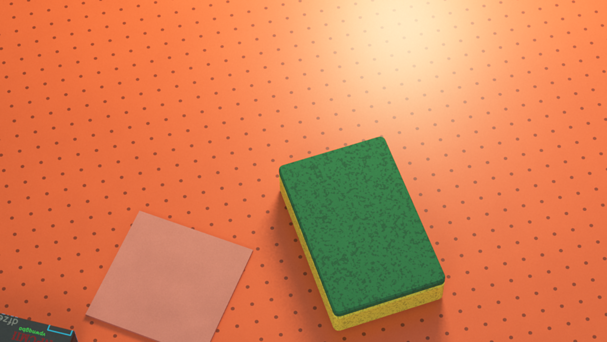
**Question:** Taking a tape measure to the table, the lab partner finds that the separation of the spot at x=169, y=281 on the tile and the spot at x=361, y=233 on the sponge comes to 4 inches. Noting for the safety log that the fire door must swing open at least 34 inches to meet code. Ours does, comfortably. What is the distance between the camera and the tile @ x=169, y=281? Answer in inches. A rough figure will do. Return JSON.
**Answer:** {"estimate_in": 30}

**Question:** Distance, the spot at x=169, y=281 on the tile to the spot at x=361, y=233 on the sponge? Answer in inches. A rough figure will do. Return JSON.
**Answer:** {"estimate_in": 4}

